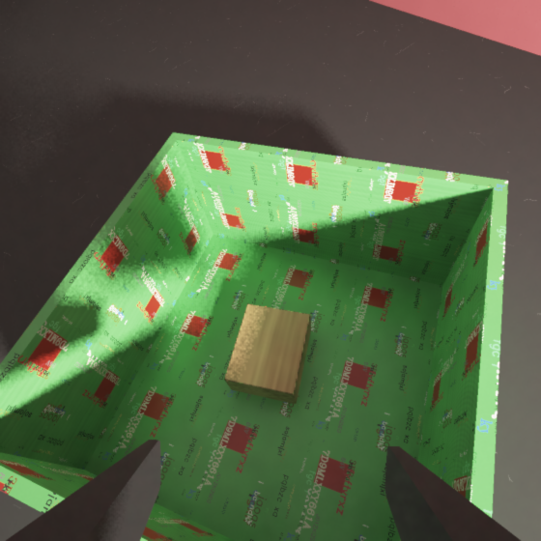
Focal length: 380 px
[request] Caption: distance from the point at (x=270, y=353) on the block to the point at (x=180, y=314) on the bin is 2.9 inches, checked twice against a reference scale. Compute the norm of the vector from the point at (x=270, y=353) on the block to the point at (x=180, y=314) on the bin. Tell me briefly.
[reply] From what you told me, 2.9 inches.
